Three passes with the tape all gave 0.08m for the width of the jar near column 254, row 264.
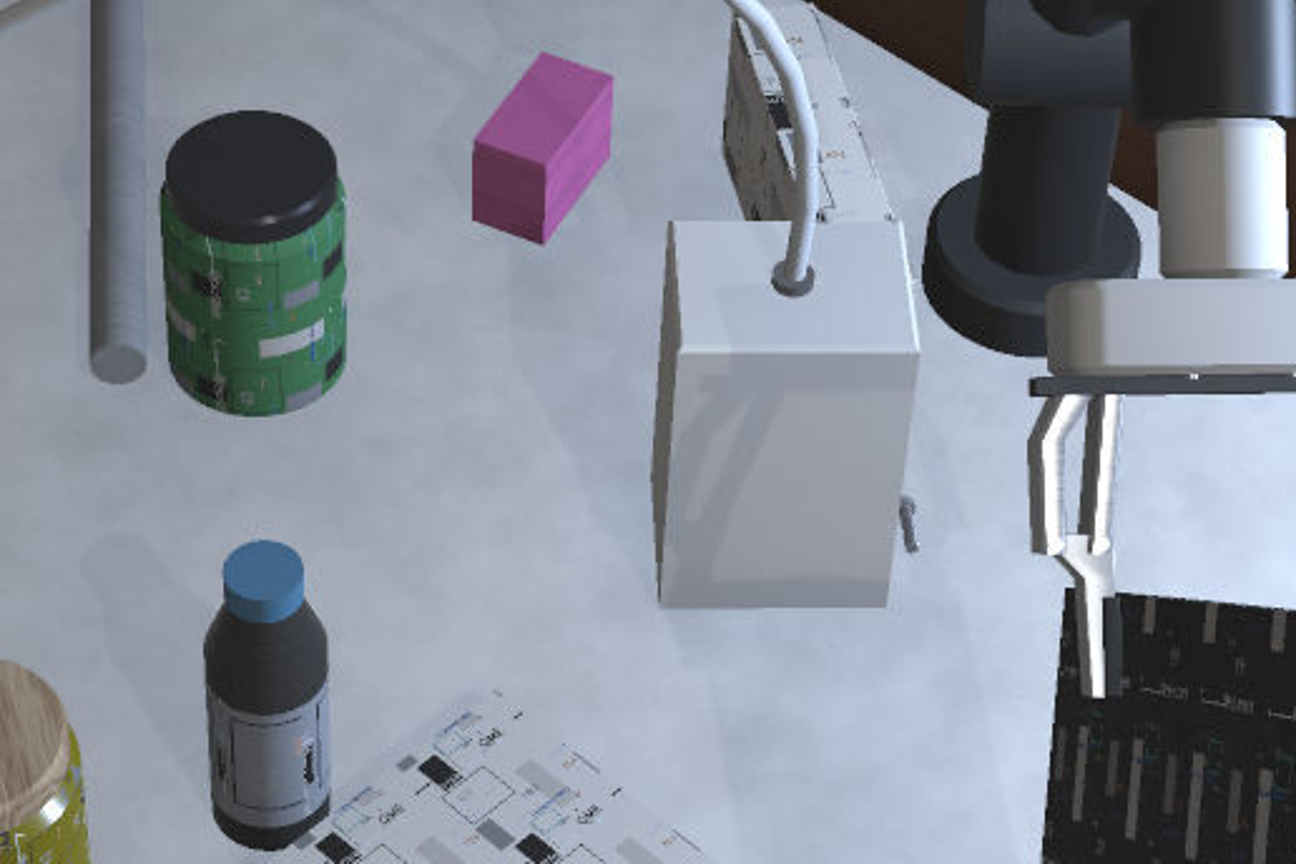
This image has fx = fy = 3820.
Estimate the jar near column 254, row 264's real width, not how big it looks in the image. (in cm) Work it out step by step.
Actual size = 8.0 cm (given)
No estimate is needed, so the answer is 8.0 cm.
